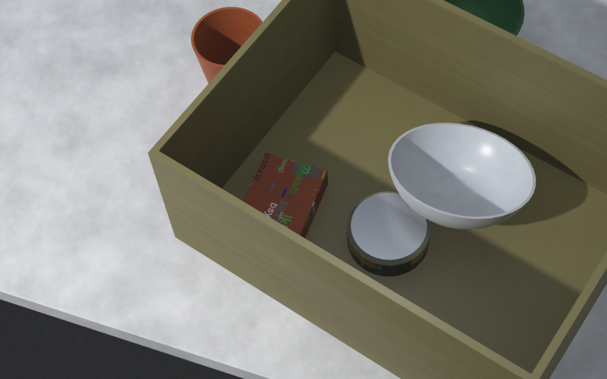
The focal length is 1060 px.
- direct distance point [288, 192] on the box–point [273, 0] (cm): 28.7
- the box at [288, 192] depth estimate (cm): 110.7
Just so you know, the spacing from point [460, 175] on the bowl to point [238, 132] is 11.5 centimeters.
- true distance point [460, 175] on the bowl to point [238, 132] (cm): 11.5
